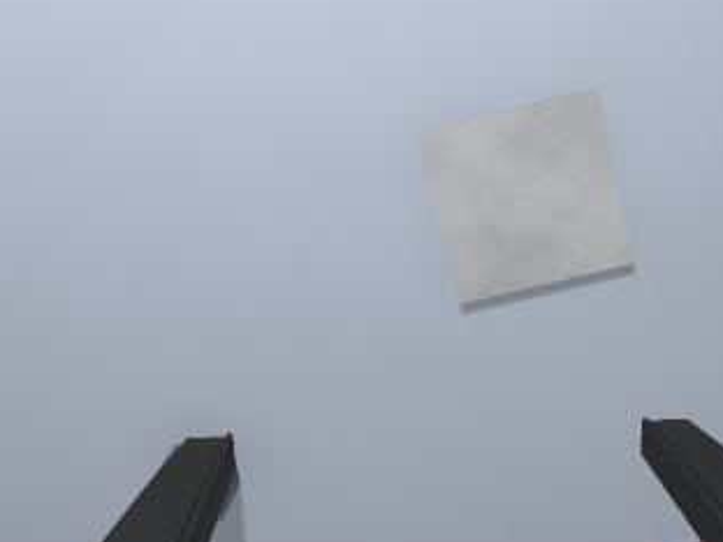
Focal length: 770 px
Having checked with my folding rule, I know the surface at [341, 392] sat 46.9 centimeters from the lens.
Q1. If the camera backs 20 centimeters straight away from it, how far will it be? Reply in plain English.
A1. That would be 66.9 centimeters.

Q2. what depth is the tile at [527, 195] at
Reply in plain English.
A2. In camera coordinates, the tile at [527, 195] has a depth of 42.6 centimeters.

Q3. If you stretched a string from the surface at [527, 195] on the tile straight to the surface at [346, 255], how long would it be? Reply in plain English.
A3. Straight-line distance, the surface at [527, 195] on the tile to the surface at [346, 255]: 10.9 centimeters.

